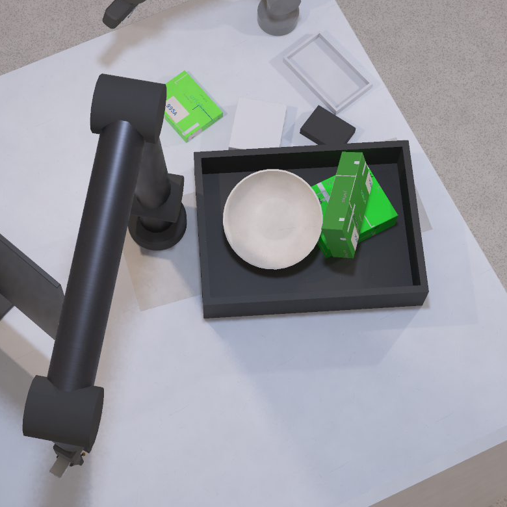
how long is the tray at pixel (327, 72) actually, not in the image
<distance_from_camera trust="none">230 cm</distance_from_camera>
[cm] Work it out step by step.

Depth ≈ 245.9 cm
Edges: (299, 45), (355, 100)
Size in the image = √((355 - 299)² + (100 - 45)²) = 78 px
Focal length ≈ 1250 px
Real size = depth × size in the image / focal length = 245.9 × 78 / 1250 = 15.3 cm
